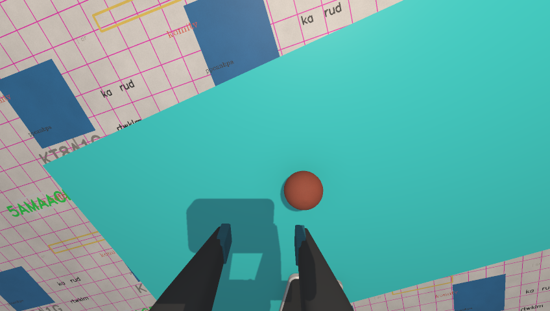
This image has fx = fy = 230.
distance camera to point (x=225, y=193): 10 inches.
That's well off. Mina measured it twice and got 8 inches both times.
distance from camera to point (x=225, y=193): 8 inches.
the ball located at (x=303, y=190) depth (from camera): 7 inches.
